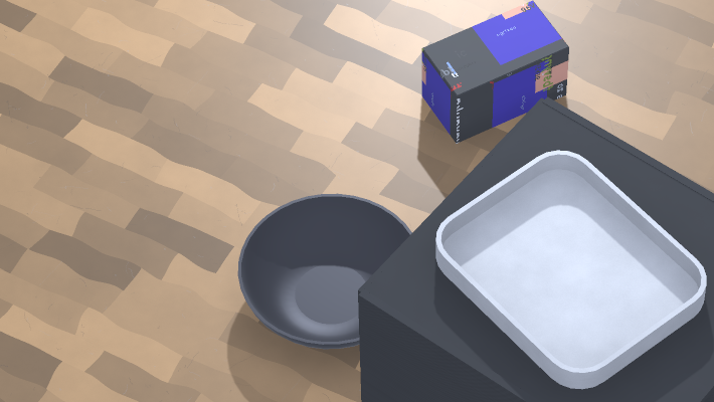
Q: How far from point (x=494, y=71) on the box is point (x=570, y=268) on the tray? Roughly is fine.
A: 0.5 metres.
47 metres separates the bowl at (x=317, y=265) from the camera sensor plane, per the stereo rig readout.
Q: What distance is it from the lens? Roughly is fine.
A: 47 metres can't be right. It looks like about 2.6 metres.
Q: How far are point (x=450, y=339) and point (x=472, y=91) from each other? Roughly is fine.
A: 0.5 metres.
